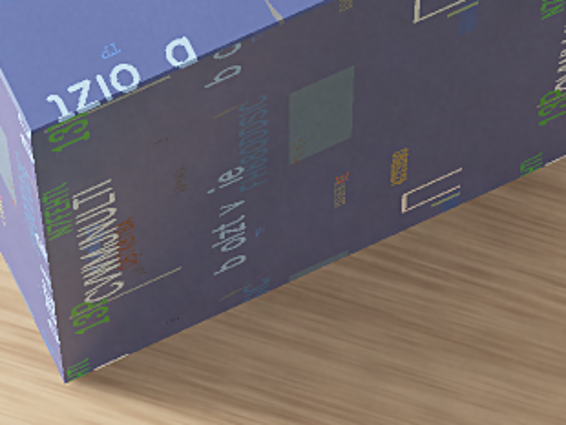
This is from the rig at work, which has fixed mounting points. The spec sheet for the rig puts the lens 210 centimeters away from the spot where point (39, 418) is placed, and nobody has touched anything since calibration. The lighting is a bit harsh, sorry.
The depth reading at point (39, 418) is 210 centimeters.
